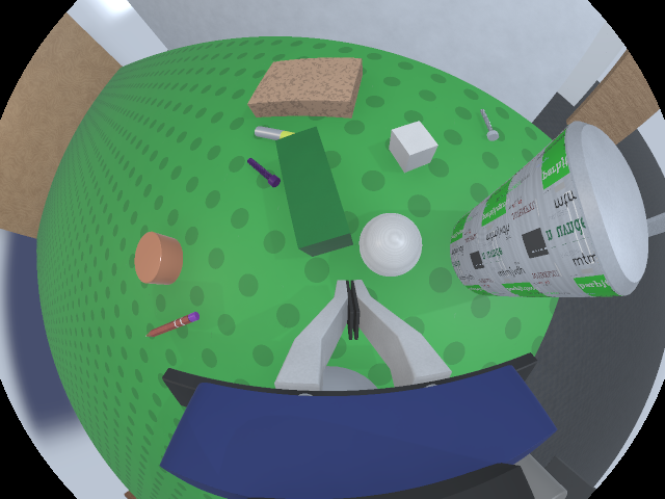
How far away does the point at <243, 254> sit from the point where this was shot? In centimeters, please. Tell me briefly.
About 17.1 centimeters.
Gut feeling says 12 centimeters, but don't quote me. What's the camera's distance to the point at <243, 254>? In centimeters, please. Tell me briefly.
Approximately 17.1 centimeters.
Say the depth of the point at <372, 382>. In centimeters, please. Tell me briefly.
About 14 centimeters.
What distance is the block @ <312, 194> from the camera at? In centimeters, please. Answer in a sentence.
It's about 13.1 centimeters away.
